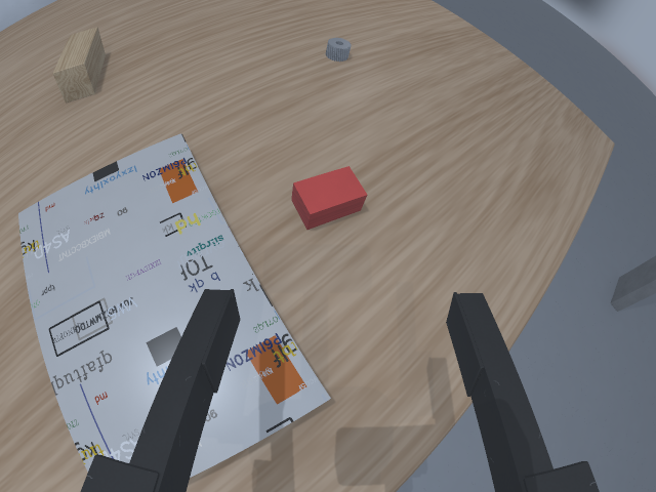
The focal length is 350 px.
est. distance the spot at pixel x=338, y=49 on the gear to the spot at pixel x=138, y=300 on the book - 33 centimetres.
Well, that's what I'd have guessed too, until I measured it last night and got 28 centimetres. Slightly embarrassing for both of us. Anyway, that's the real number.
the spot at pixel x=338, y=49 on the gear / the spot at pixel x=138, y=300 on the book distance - 28 centimetres.
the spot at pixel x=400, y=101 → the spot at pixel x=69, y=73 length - 30 centimetres.
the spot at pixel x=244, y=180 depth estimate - 24 centimetres.
